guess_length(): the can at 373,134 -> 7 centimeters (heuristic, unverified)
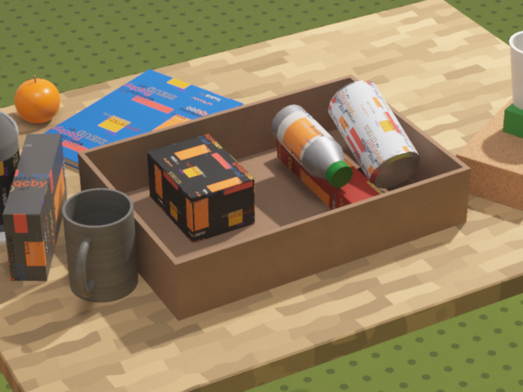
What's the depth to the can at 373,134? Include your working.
Physical size ≈ 13.2 cm
Edges: (345, 86), (402, 181)
Apparent size = √((402 − 345)² + (181 − 86)²) = 111 px
Focal length ≈ 1510 px
Depth = focal length × physical size / apparent size = 1510 × 13.2 / 111 = 179.6 cm
